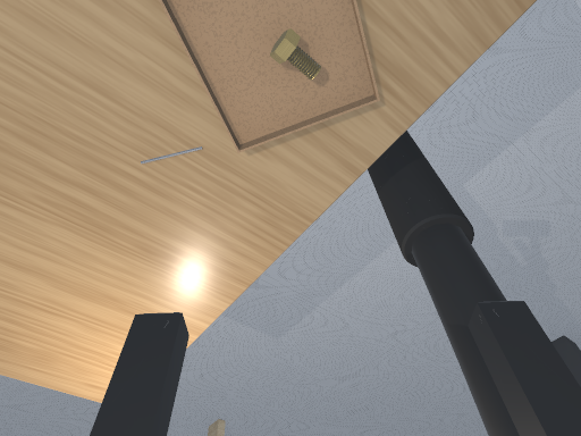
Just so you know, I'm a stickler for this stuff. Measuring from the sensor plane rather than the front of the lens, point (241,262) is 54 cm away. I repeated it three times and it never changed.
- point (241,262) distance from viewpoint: 54 cm
